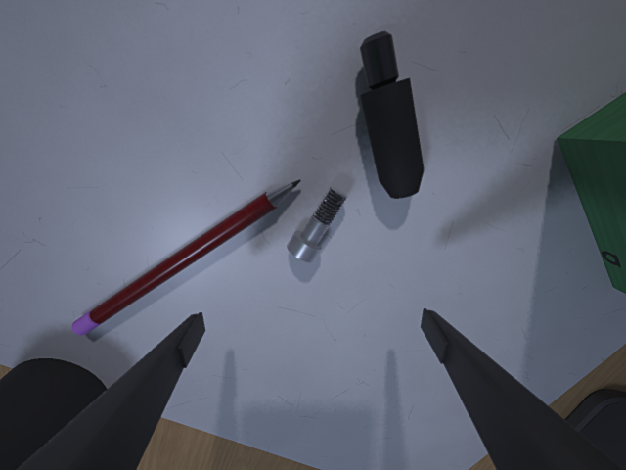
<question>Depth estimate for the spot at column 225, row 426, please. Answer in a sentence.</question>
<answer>It's about 15.4 cm away.</answer>
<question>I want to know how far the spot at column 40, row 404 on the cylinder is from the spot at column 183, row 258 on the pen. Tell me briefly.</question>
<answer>Estimated: 8.8 cm.</answer>
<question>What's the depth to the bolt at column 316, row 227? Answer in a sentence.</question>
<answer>The camera is 10.2 cm from the bolt at column 316, row 227.</answer>
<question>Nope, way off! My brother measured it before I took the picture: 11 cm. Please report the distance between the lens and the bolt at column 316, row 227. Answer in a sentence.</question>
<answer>The camera is 11 cm from the bolt at column 316, row 227.</answer>
